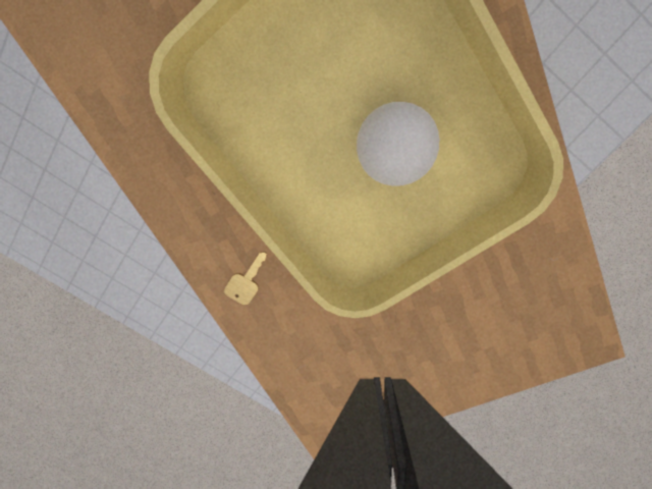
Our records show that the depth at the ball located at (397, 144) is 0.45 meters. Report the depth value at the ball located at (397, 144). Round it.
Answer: 0.45 meters
